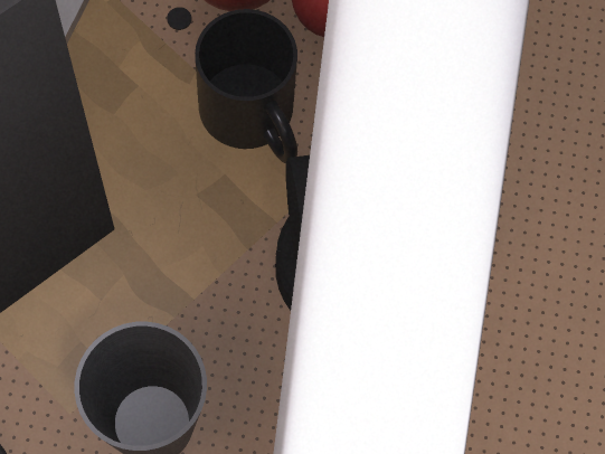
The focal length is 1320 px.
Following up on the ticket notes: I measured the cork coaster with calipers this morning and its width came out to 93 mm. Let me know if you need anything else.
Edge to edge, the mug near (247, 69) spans 69 mm.
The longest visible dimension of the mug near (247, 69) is 105 mm.
